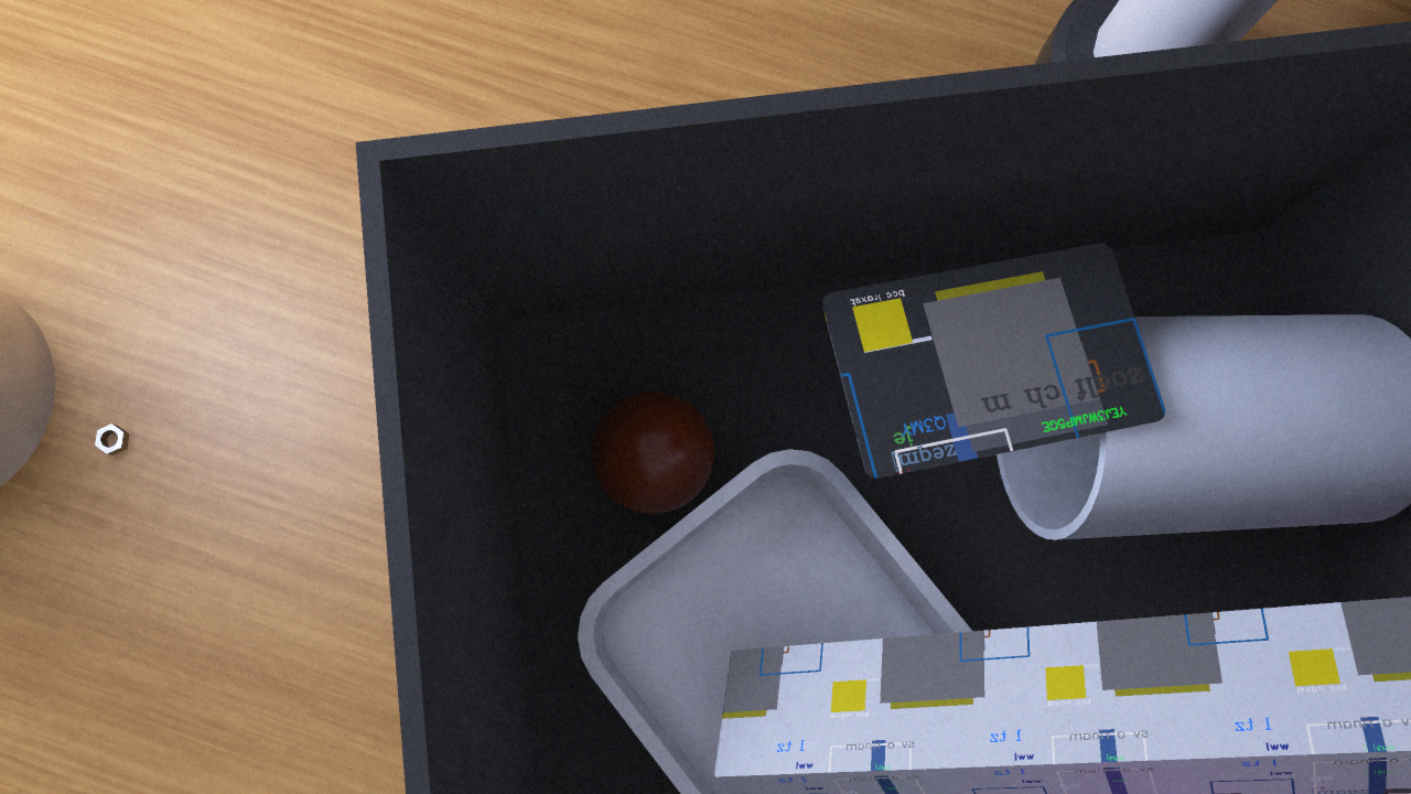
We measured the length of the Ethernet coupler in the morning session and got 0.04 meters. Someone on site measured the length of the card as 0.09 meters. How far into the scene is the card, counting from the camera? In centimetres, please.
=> About 34.8 centimeters.
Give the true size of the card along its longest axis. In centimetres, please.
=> 9 centimeters.
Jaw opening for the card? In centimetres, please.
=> About 5.6 centimeters.
